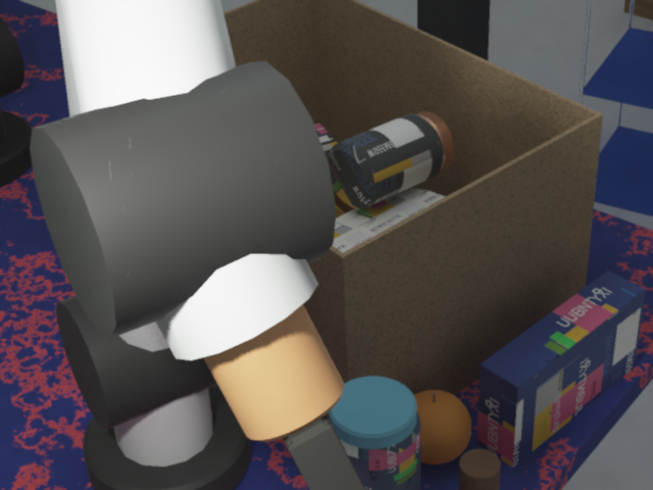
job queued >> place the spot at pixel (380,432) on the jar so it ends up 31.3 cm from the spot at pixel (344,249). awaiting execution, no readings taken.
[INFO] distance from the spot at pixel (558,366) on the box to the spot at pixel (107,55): 55.6 cm
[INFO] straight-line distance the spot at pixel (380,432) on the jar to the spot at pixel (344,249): 27.3 cm
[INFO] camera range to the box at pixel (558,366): 103.4 cm
